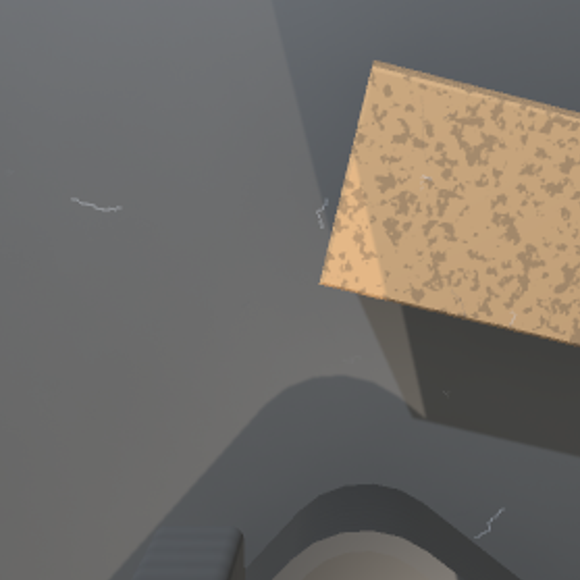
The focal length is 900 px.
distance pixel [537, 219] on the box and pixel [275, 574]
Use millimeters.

118

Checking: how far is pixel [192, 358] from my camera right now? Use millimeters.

249

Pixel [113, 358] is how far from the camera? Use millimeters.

251

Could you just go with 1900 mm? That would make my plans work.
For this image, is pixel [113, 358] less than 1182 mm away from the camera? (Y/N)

Y

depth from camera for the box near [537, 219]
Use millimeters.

182

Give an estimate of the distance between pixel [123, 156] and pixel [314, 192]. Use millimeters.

50

